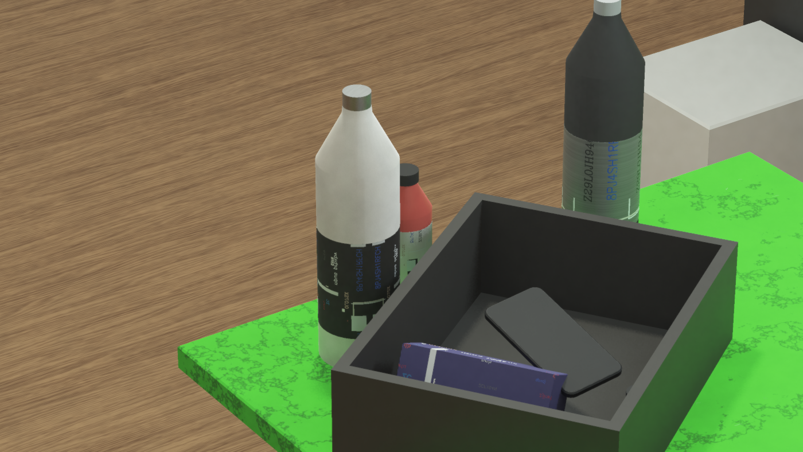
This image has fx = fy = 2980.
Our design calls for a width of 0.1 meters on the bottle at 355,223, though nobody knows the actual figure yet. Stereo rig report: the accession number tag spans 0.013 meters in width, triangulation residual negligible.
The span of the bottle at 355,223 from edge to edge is 0.09 meters.
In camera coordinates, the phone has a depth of 3.04 meters.
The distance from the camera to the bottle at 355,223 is 3.09 meters.
